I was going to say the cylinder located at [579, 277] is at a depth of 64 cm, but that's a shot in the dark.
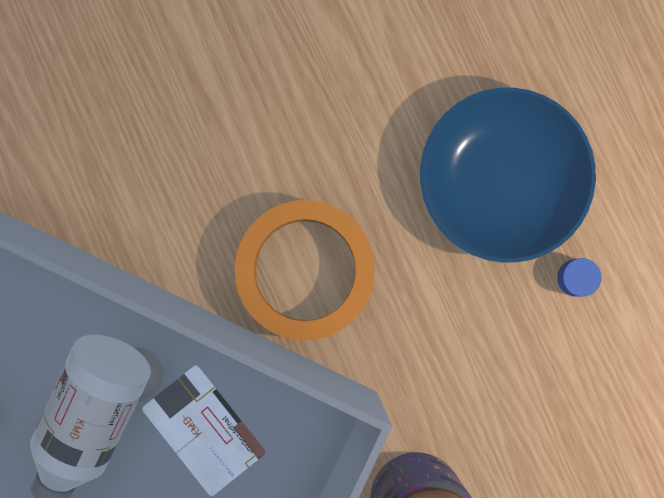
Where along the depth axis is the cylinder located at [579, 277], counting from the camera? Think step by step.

Actual span ≈ 3.2 cm
Endpoints: (557, 277), (601, 277)
Span in the image = 601 − 557 = 44 px
Focal length ≈ 1090 px
Depth = focal length × actual span ÷ span in the image = 1090 × 3.2 ÷ 44 = 79.3 cm
